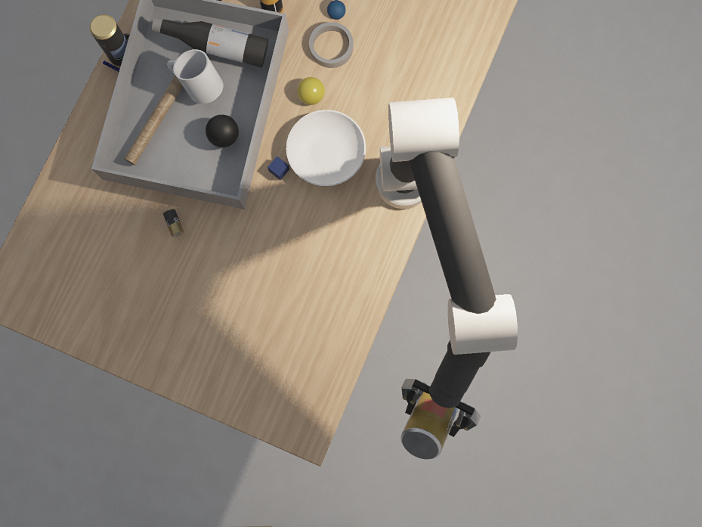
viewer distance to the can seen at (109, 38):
1.65 metres
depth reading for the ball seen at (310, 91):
1.71 metres
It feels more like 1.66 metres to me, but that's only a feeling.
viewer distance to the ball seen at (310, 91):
1.71 metres
